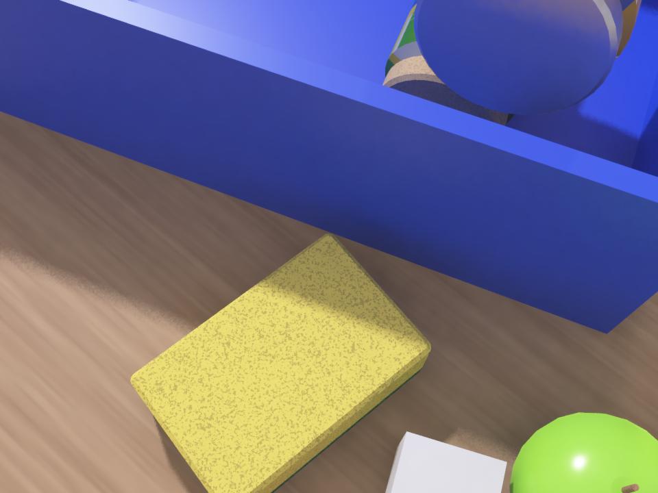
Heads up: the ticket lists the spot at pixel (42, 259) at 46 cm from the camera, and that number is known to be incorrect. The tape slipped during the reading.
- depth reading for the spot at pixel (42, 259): 37 cm
